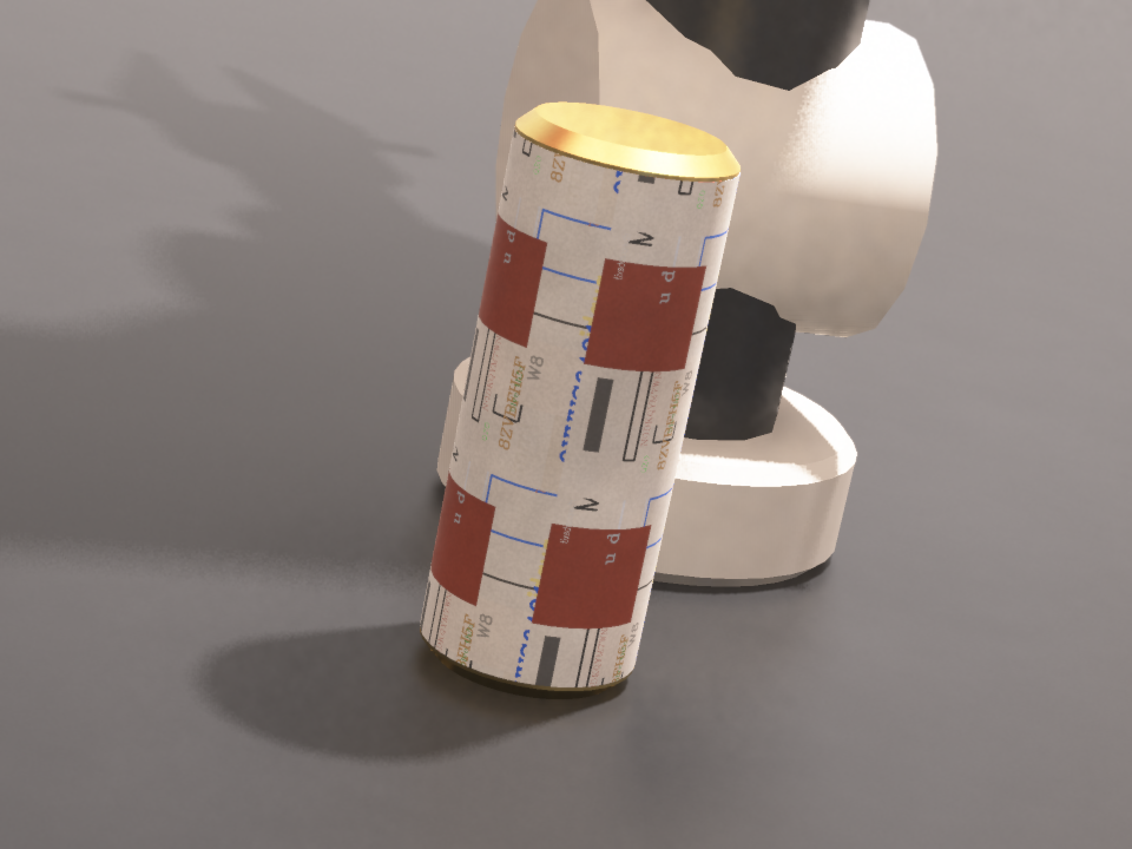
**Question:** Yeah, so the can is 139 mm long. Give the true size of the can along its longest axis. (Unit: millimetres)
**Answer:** 139 mm.

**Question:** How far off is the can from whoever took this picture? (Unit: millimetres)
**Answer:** 628 mm from the camera.

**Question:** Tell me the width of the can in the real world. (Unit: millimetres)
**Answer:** 52 mm

